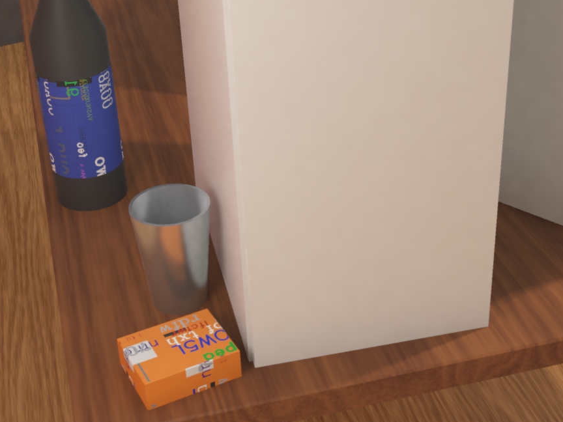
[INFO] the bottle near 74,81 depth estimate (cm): 100.8
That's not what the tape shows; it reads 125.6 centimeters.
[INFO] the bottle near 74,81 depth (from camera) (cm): 125.6
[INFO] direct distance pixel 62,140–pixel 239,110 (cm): 45.1
